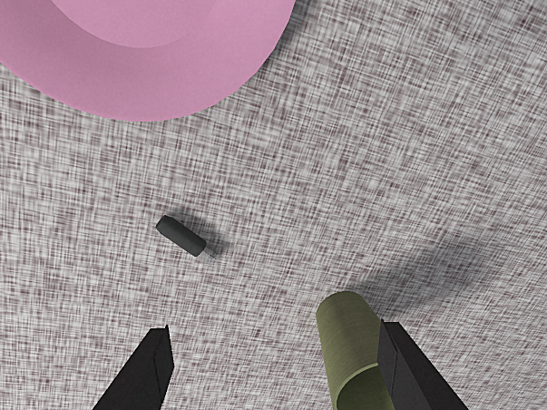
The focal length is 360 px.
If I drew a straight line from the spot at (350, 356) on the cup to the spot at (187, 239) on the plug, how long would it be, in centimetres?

Around 14.8 cm

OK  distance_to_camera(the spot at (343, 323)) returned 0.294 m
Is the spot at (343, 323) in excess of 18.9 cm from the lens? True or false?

True

